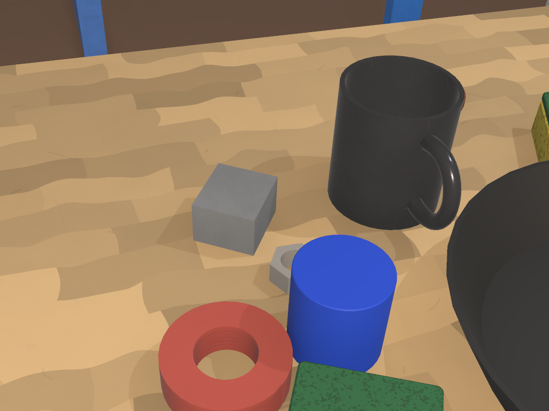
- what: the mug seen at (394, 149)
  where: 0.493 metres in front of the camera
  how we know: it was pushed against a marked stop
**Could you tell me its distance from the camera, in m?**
0.493 meters.

